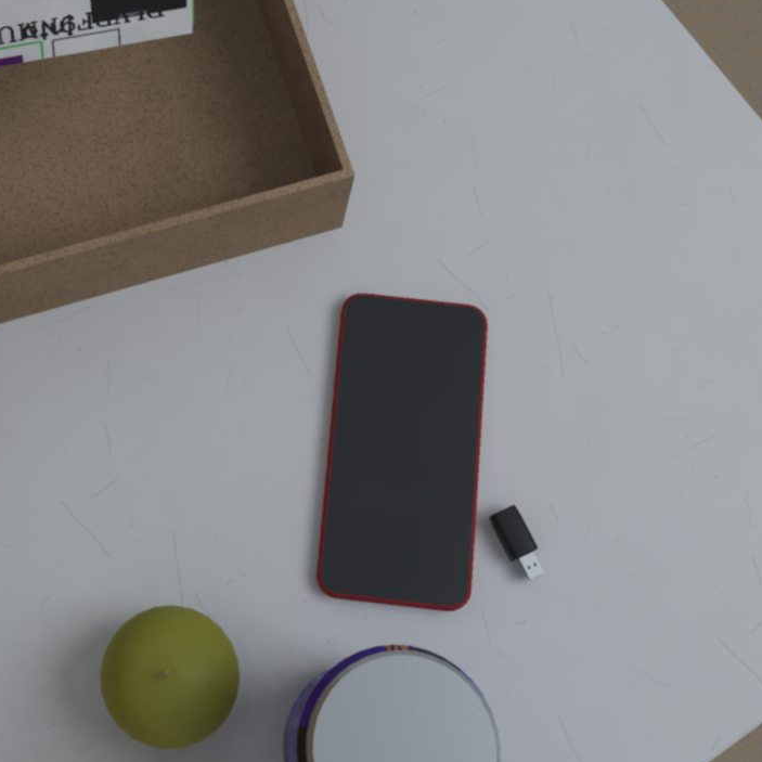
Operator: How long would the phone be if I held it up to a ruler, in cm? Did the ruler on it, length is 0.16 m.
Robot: 16 centimeters end to end.
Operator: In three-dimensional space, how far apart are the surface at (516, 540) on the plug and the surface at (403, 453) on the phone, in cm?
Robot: 7.1 centimeters
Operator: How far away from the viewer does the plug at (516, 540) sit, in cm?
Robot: 71.3 centimeters.
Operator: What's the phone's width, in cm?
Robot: 7.8 centimeters
